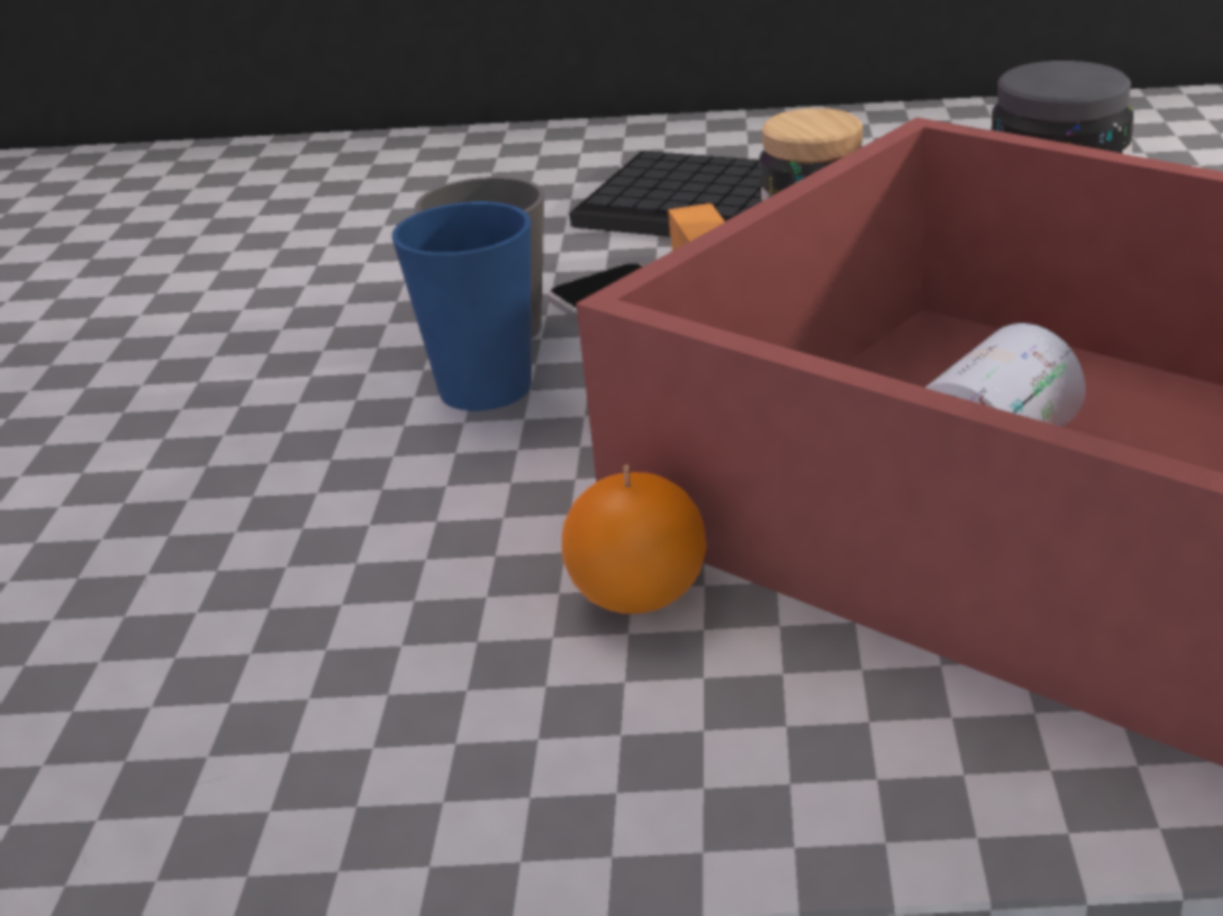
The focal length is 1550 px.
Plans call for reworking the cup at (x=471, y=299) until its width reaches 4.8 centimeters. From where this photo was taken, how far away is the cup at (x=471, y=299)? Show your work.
True size ≈ 6.3 cm
Endpoints: (413, 308), (530, 304)
Size in the image = √((530 − 413)² + (308 − 304)²) = 117 px
Distance = focal length × true size ÷ size in the image = 1550 × 6.3 ÷ 117 = 83.5 cm
